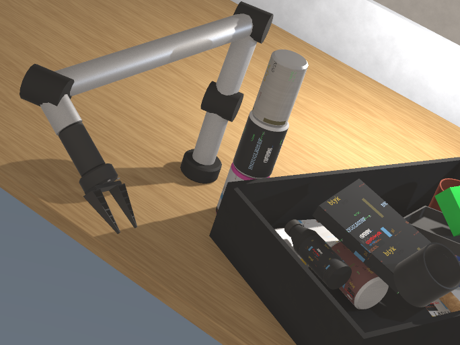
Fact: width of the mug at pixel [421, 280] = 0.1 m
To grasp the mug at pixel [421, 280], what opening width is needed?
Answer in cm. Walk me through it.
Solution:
True size ≈ 10.0 cm (from the question)
Answer: 10.0 cm
